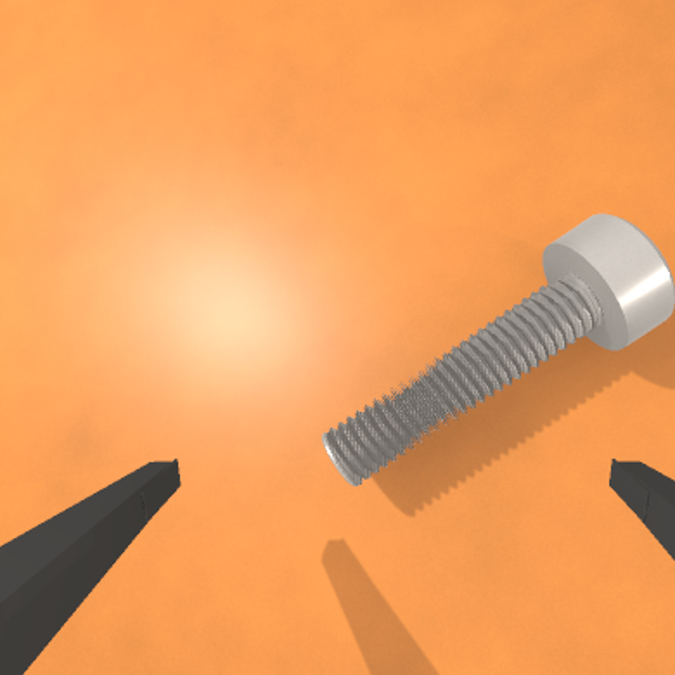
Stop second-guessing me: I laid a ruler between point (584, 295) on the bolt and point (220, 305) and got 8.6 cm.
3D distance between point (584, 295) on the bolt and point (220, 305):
8.6 cm.
